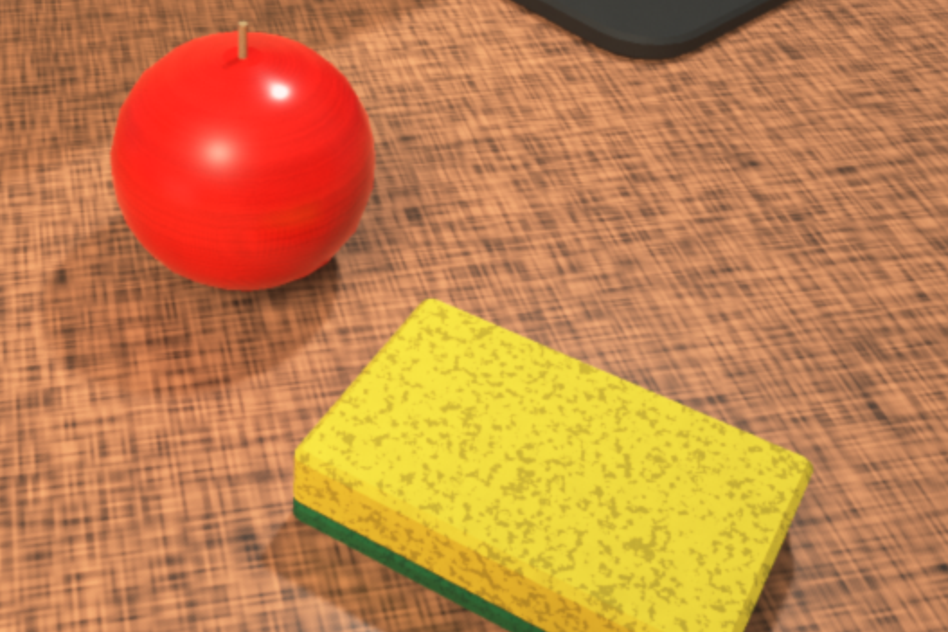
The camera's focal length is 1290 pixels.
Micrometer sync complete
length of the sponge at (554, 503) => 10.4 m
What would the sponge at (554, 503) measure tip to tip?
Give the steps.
10.4 m can't be right, so I'll go by the picture.
Depth ≈ 29.6 cm
Opposite edges: (331, 408), (757, 596)
Size in the image = √((757 - 331)² + (596 - 408)²) = 466 px
Real size = depth × size in the image / focal length = 29.6 × 466 / 1290 = 10.7 cm
